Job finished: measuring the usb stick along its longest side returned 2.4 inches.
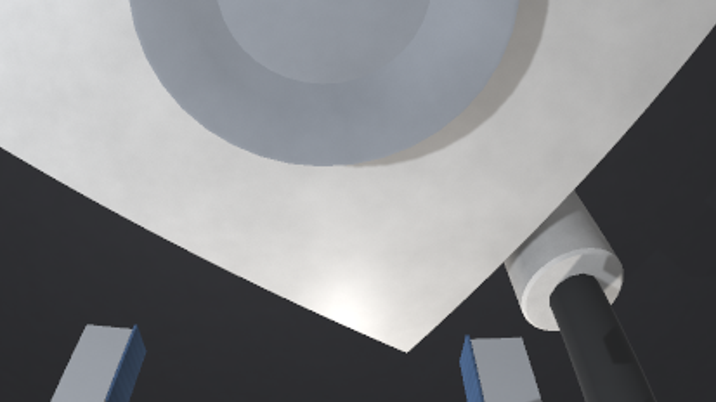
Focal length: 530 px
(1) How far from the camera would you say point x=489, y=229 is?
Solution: 15 inches
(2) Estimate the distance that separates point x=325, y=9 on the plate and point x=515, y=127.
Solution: 5.7 inches
